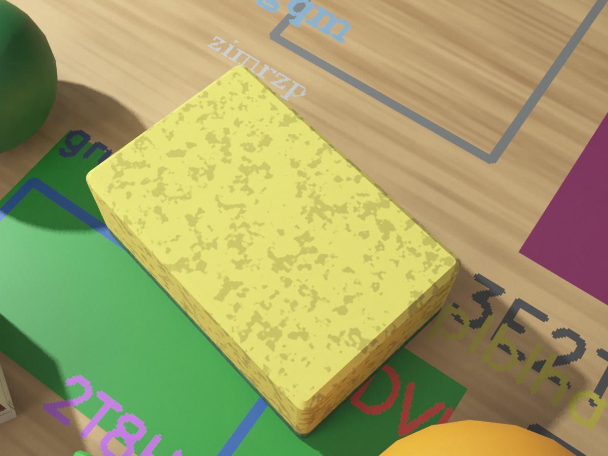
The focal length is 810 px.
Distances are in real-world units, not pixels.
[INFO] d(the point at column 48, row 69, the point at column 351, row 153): 11.1 centimeters
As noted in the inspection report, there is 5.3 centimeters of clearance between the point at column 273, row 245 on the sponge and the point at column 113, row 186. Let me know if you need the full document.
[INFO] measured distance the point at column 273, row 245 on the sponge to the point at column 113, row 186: 5.3 centimeters
